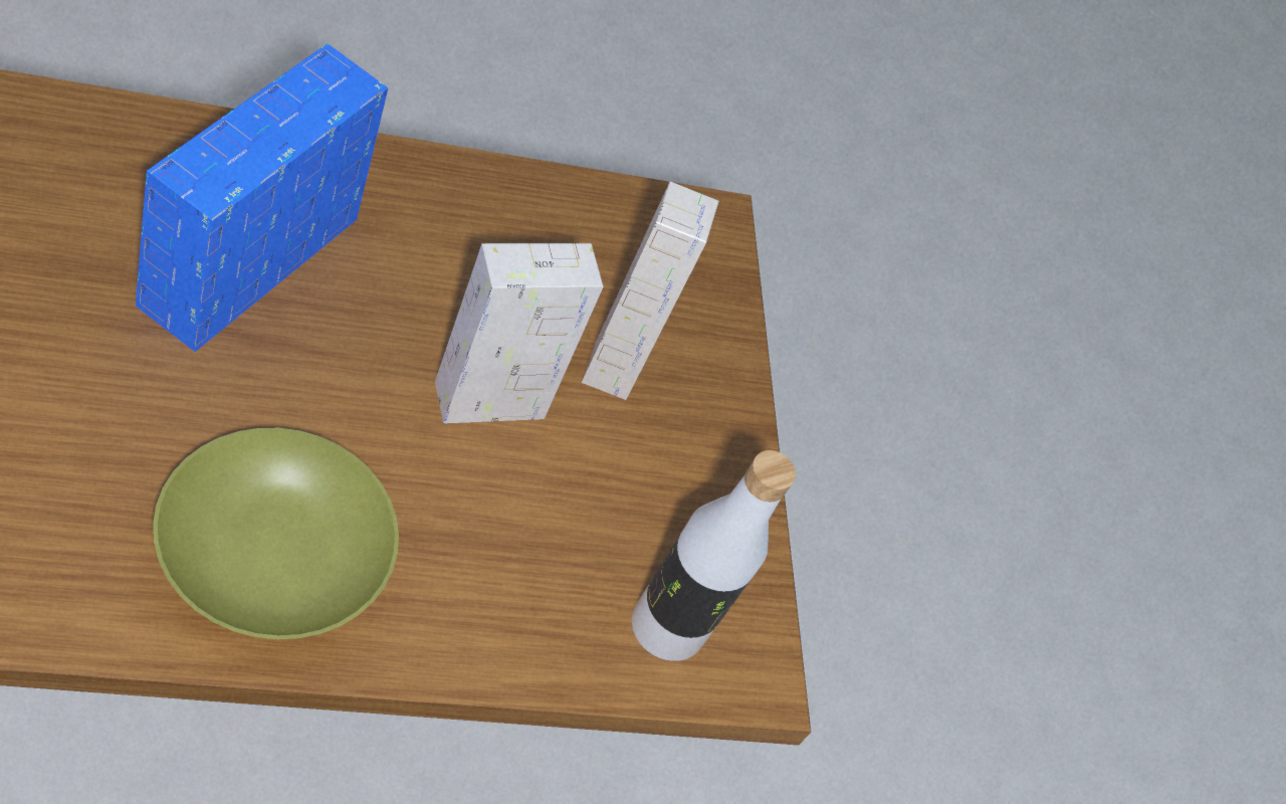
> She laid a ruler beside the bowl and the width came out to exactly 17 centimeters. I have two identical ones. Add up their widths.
34 centimeters
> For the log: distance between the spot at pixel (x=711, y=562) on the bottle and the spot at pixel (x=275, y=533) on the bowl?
approx. 32.3 centimeters
